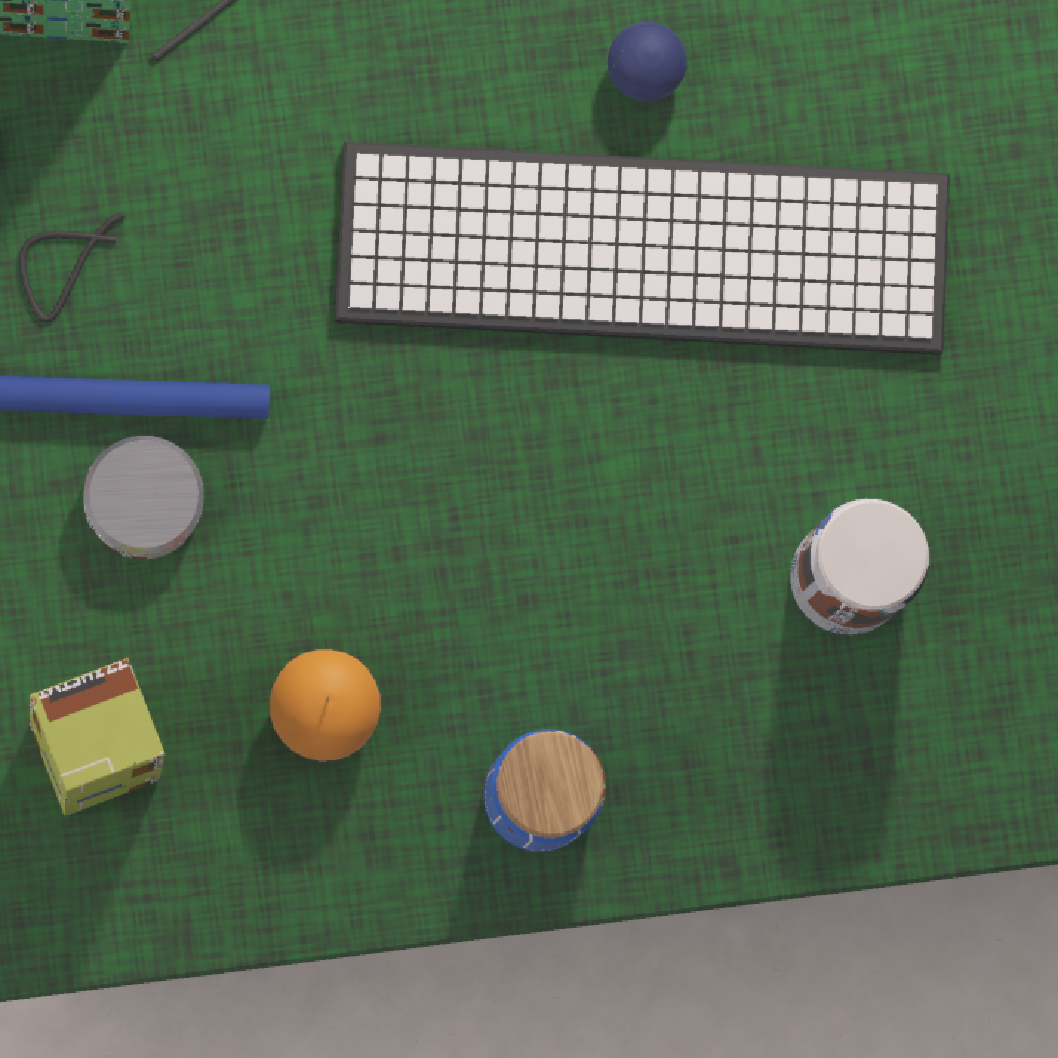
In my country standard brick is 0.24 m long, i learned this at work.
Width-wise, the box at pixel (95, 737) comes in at 0.08 m.
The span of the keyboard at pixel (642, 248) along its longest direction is 0.43 m.
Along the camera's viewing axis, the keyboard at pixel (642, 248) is 4.18 m out.
